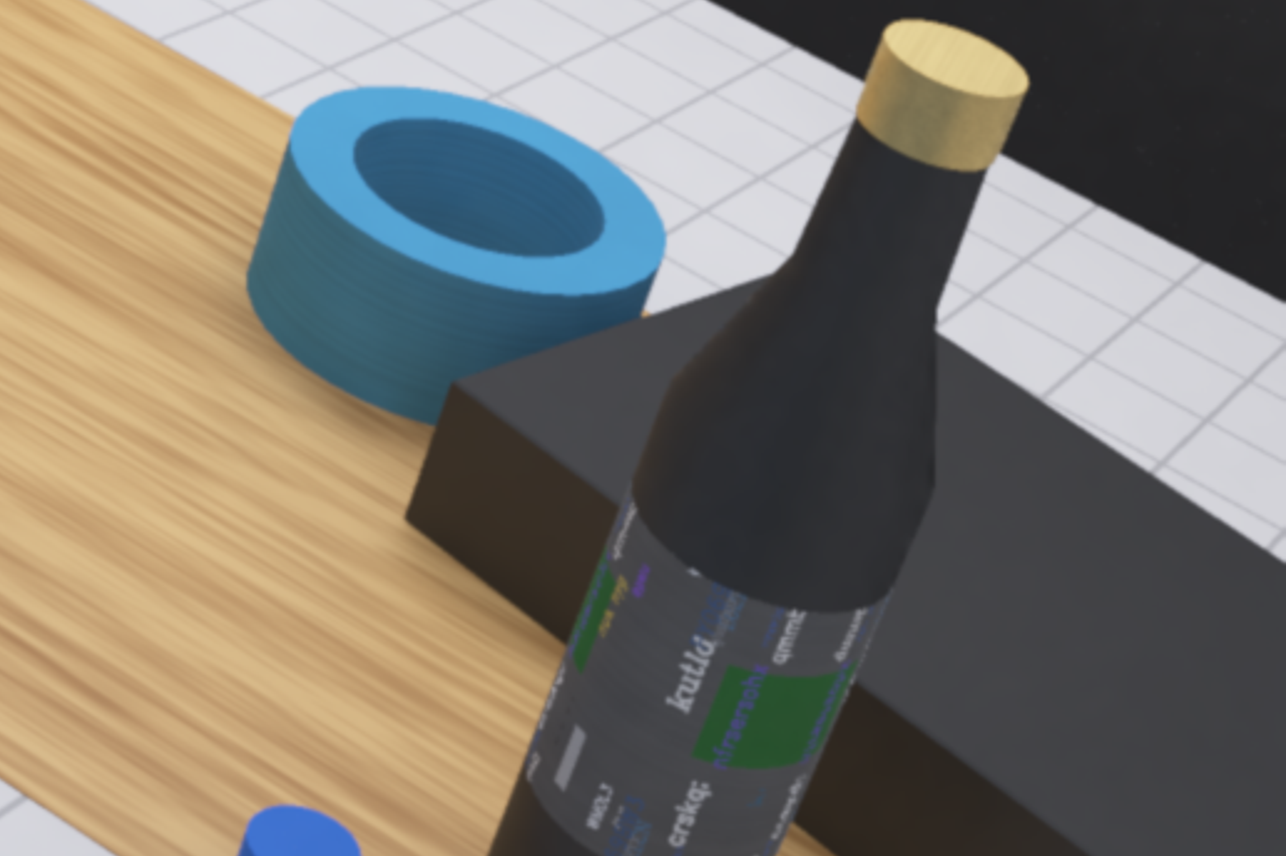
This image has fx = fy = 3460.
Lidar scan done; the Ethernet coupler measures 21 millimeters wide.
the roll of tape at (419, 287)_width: 108 millimeters
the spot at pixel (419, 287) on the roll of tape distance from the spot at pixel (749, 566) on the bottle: 250 millimeters
